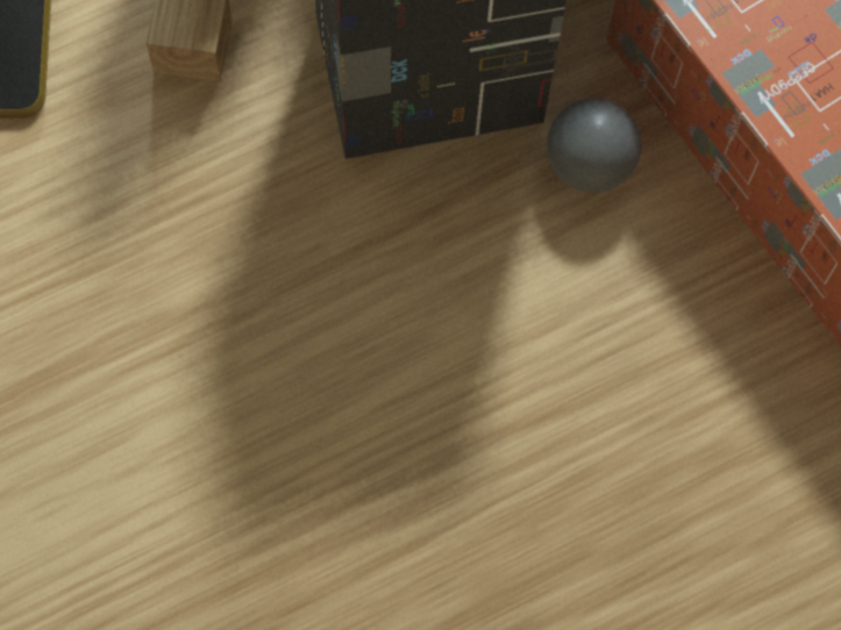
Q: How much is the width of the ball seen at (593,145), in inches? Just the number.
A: 1.6
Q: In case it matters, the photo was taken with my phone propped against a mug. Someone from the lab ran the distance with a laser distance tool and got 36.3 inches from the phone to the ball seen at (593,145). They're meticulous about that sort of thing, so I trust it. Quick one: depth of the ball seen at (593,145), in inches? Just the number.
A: 36.3
